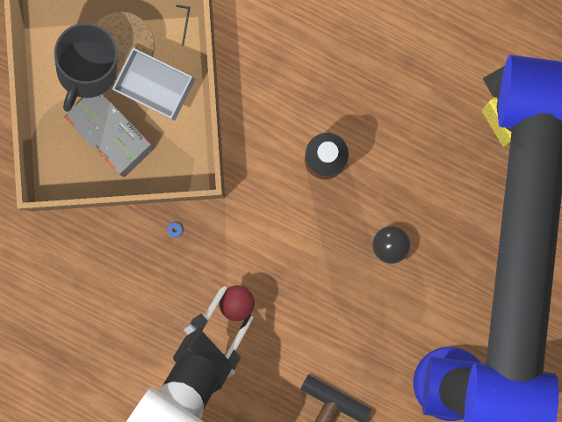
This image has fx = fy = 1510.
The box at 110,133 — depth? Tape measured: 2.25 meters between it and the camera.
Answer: 2.25 meters
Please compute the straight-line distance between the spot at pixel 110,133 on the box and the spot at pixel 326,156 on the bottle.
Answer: approx. 0.33 meters
